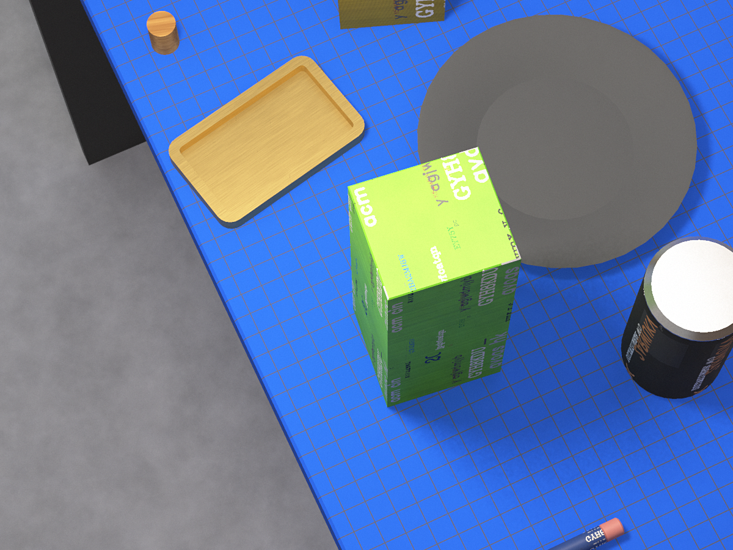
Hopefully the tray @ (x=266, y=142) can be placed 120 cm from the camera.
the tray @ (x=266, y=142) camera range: 127 cm.
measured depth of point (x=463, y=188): 104 cm.
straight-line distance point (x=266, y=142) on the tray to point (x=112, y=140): 98 cm.
